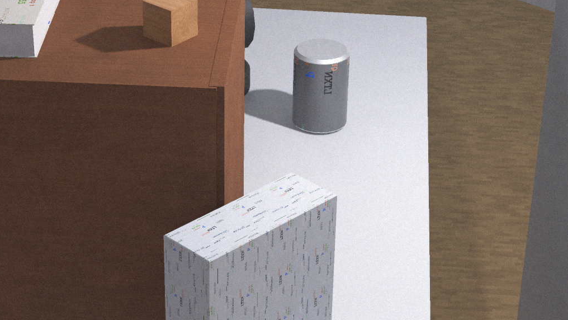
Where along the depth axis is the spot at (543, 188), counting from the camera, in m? 2.26
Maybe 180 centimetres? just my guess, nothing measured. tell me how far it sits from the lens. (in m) 2.26
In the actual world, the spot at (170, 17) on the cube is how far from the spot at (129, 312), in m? 0.31
